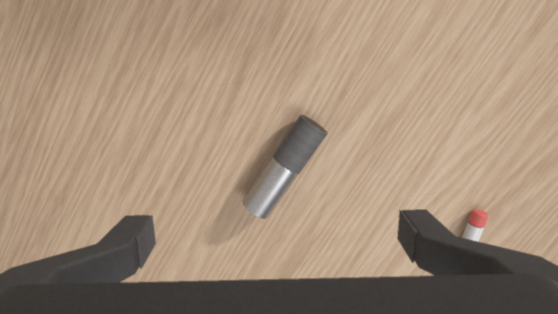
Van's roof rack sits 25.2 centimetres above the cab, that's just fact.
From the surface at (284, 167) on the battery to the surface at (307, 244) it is 7.3 centimetres.
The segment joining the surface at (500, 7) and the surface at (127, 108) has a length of 23.9 centimetres.
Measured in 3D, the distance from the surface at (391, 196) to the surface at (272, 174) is 9 centimetres.
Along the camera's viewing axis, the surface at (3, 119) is 25.2 centimetres out.
